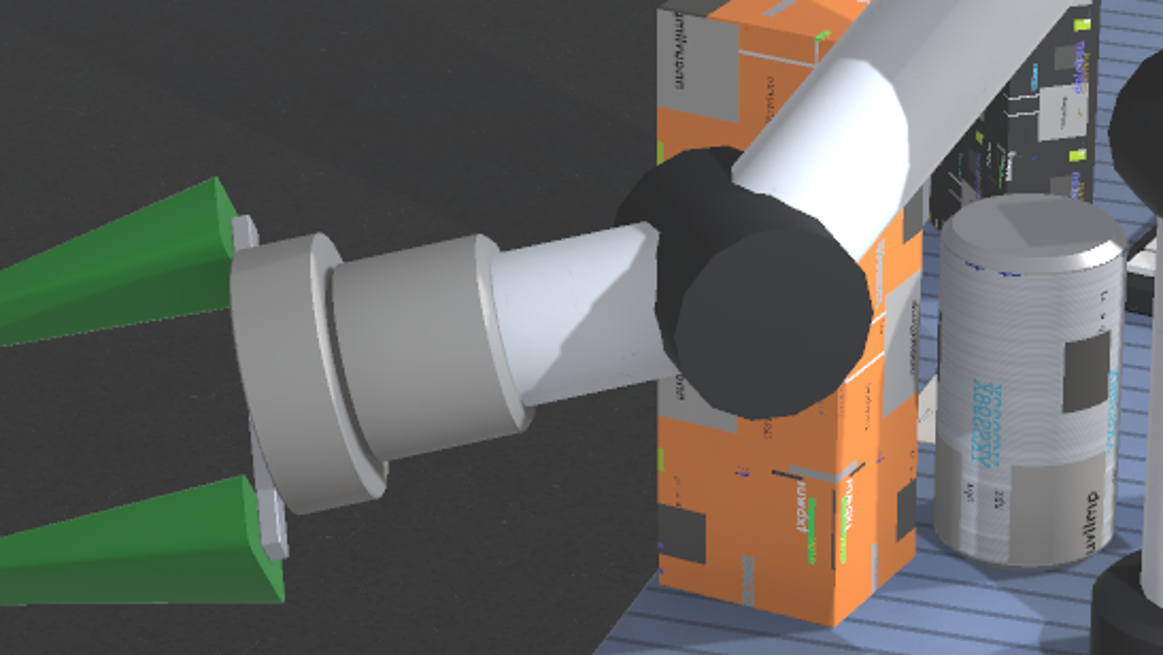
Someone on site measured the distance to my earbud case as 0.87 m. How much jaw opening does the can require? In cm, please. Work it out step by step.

Distance from the camera: about 174.6 cm
Endpoints: (938, 379), (1121, 385)
Size in pixels = sqrt((1121 - 938)^2 + (385 - 379)^2) = 183 px
Focal length: about 4930 px
Physical size = distance from the camera * size in pixels / focal length = 174.6 * 183 / 4930 = 6.5 cm
